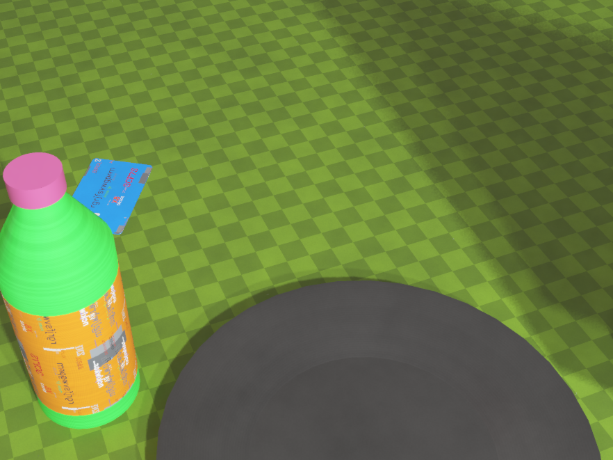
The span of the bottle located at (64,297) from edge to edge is 6.5 cm.
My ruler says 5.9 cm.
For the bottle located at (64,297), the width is 5.9 cm.
